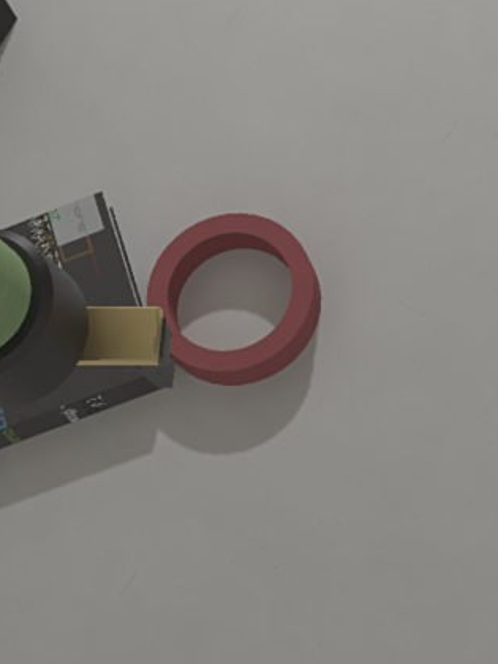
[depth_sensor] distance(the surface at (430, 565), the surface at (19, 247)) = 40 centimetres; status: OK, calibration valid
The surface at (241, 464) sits 116 centimetres from the camera.
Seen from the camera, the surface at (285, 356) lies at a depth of 117 centimetres.
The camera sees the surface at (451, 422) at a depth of 115 centimetres.
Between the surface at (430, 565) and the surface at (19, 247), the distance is 40 centimetres.
